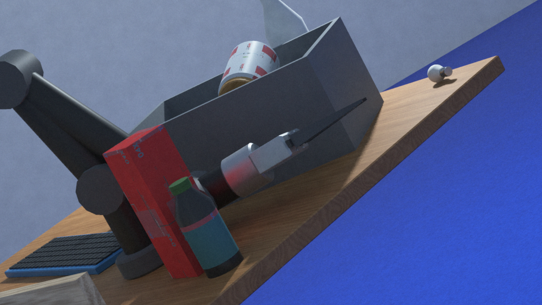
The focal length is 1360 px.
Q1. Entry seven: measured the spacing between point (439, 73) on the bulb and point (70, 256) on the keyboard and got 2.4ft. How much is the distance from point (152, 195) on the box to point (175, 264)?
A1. 0.4ft

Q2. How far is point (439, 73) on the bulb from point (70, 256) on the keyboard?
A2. 2.4ft

